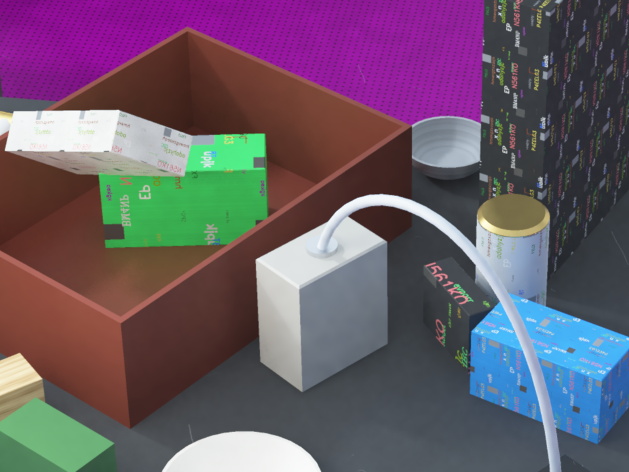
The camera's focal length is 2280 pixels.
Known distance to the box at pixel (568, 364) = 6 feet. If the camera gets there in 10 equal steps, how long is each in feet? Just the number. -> 0.6
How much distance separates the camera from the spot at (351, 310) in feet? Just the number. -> 6.3
